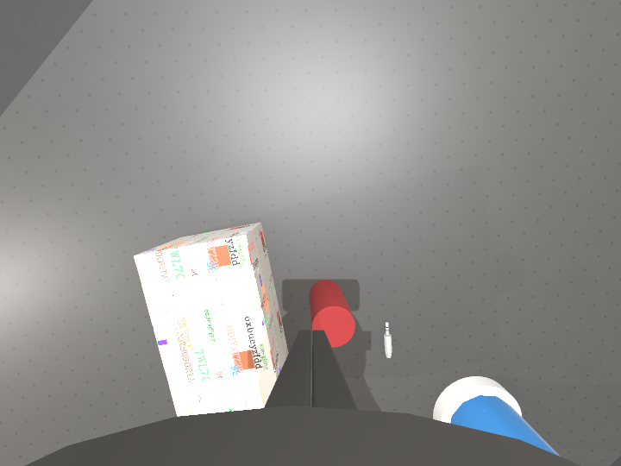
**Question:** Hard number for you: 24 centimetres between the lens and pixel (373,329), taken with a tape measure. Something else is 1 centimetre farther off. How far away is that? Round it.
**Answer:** 25 centimetres

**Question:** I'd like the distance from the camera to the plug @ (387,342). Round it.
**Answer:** about 24 centimetres

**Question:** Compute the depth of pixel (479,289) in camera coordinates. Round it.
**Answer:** about 24 centimetres

